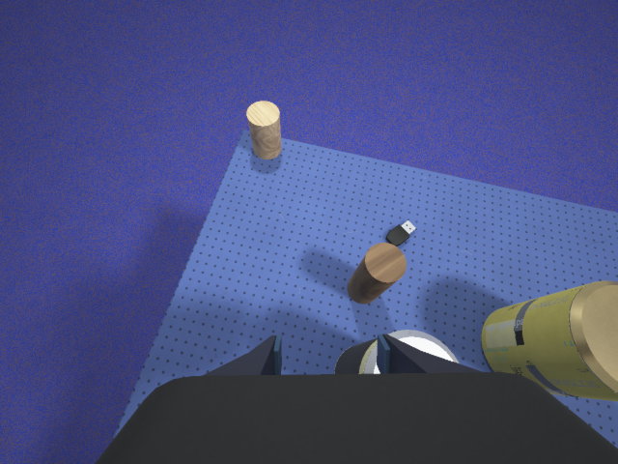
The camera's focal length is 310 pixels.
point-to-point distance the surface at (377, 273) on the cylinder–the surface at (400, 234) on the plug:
11.3 cm
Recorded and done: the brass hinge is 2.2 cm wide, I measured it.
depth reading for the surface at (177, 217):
116.6 cm
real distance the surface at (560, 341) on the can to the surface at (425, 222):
16.5 cm
